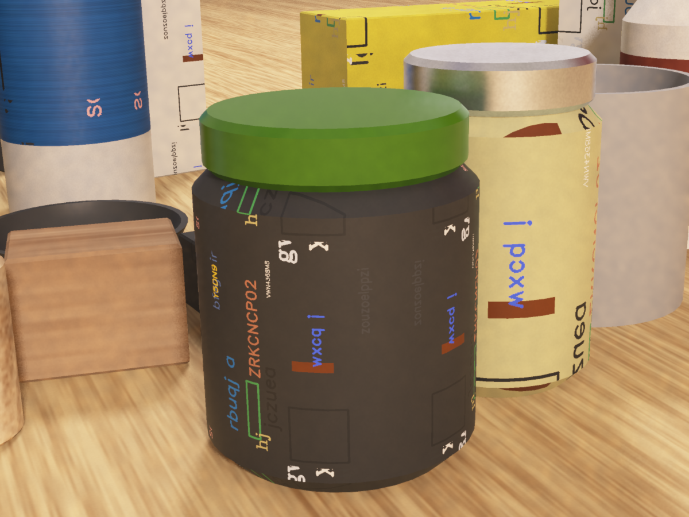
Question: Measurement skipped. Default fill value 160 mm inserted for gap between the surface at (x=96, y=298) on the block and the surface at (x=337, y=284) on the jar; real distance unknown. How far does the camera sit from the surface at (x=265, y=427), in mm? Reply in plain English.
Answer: Seen from the camera, the surface at (x=265, y=427) lies at a depth of 265 mm.

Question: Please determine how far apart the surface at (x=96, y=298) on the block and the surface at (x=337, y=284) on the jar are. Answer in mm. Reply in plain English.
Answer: As the crow flies, the surface at (x=96, y=298) on the block to the surface at (x=337, y=284) on the jar is 120 mm.

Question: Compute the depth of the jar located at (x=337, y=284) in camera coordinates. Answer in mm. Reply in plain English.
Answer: The jar located at (x=337, y=284) has a depth from the camera of 249 mm.

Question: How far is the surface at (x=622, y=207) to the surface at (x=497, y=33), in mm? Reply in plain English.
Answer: Straight-line distance, the surface at (x=622, y=207) to the surface at (x=497, y=33): 220 mm.

